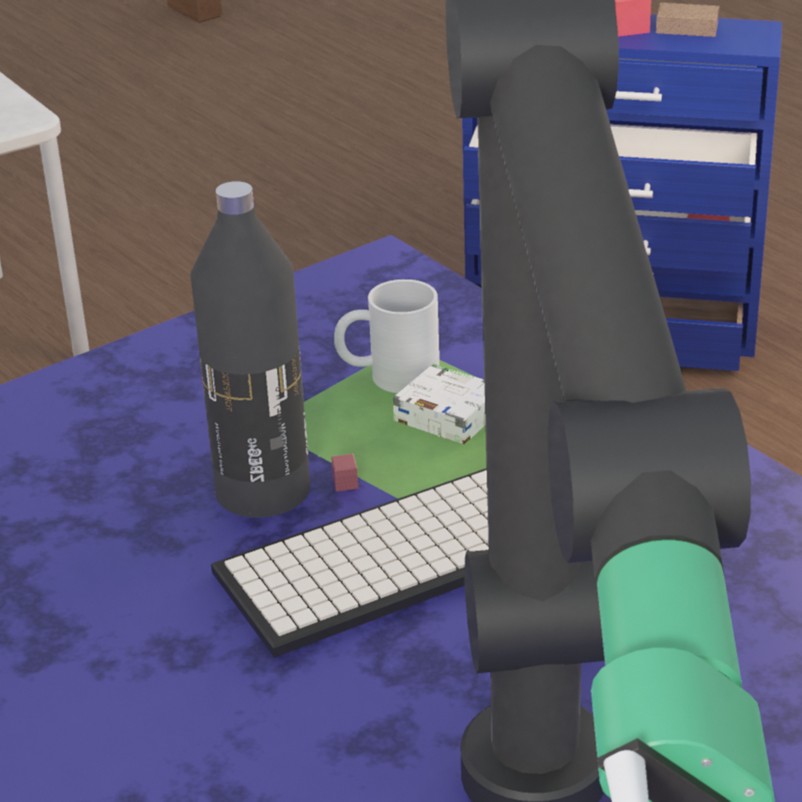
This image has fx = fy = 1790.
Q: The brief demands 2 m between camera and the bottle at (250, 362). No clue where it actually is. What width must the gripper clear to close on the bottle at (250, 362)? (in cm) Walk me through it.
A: Distance from the camera ≈ 156.3 cm
Edges: (199, 353), (298, 345)
Apparent span = √((298 - 199)² + (353 - 345)²) = 99 px
Real span = distance from the camera · apparent span / focal length = 156.3 · 99 / 1790 = 8.6 cm
